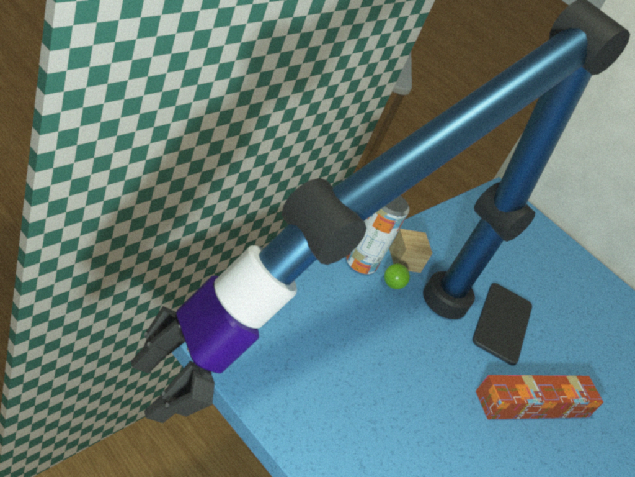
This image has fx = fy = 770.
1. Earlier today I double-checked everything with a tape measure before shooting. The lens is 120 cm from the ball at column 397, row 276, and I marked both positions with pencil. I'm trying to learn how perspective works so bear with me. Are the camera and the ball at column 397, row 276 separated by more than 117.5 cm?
Yep
